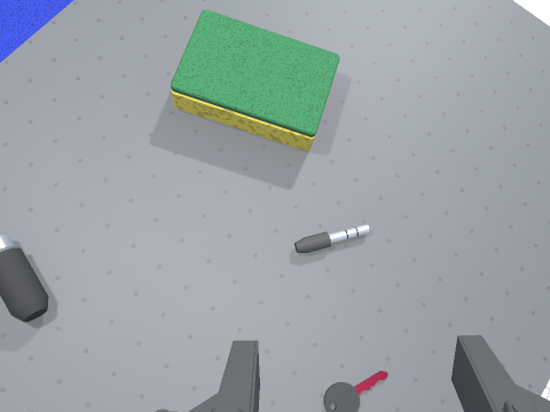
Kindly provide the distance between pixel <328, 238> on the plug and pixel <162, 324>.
120 mm
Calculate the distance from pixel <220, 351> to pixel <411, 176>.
183 mm
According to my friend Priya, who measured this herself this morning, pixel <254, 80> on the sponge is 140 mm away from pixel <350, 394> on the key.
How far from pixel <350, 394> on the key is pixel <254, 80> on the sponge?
140 mm
